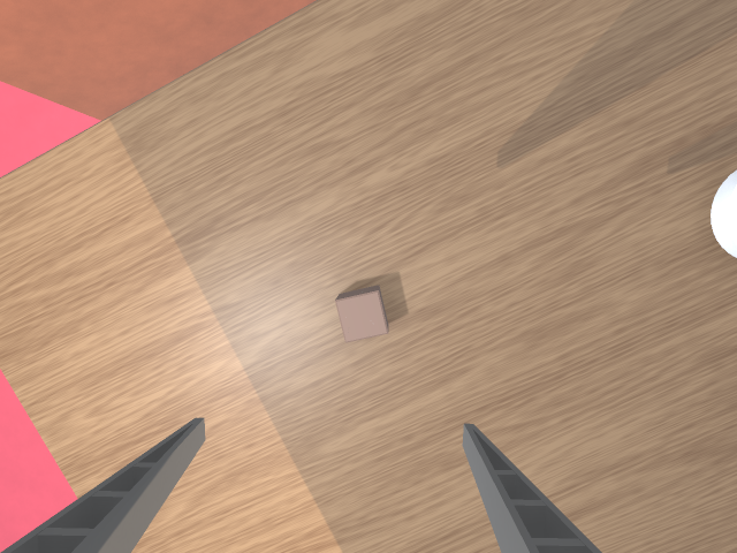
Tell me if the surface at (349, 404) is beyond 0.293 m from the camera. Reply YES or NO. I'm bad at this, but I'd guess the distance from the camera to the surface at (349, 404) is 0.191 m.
YES.
